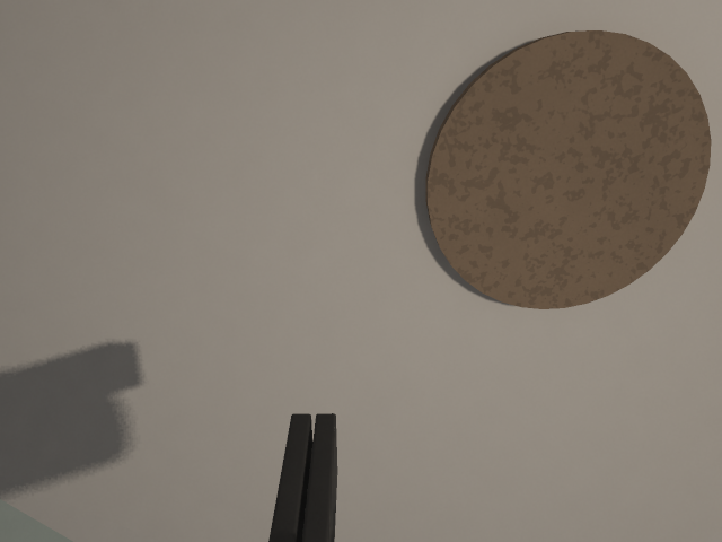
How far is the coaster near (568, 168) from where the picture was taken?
16.1 centimetres
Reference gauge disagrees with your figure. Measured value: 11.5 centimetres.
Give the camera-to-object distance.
11.5 centimetres
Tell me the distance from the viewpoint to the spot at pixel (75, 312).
12.9 centimetres
